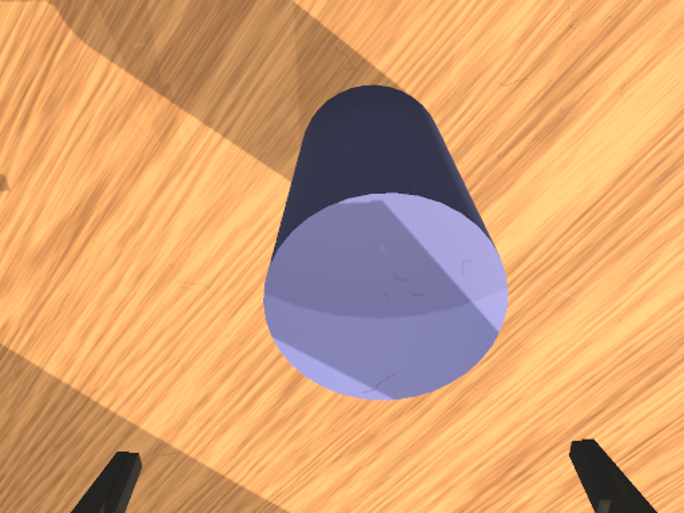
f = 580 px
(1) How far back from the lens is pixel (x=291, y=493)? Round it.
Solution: About 21 cm.
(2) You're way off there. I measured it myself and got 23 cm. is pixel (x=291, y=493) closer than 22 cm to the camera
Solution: No
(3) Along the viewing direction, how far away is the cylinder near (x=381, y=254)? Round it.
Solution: That's 9 cm.
